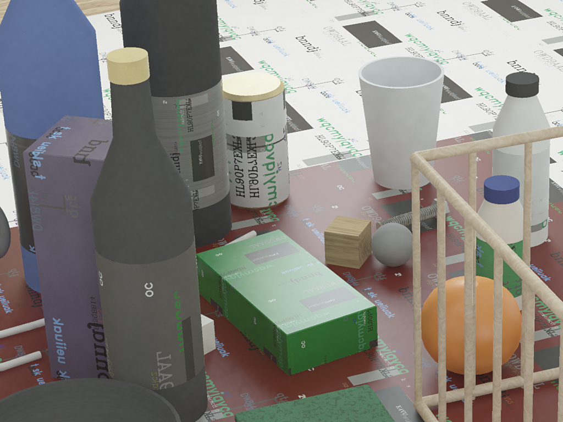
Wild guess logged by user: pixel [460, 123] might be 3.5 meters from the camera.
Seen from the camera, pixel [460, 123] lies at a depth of 3.34 meters.
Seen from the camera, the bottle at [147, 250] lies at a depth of 1.24 meters.
